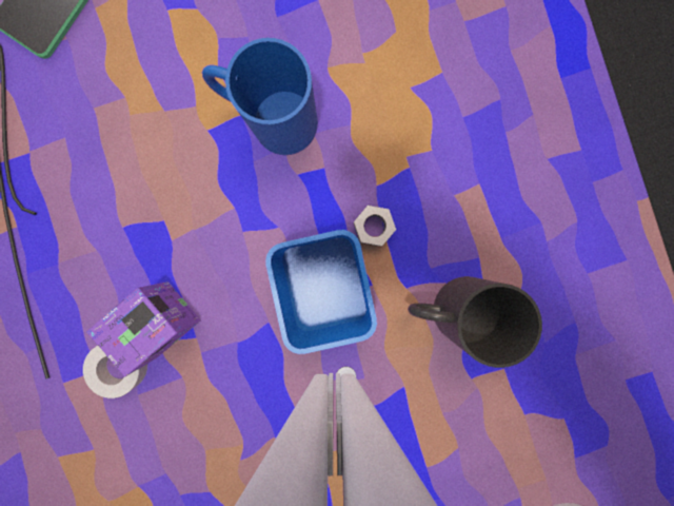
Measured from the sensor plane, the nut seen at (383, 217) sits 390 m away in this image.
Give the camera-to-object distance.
390 m can't be right. It looks like about 389 mm.
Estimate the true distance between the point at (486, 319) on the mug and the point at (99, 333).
~390 mm
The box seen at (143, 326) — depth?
~347 mm
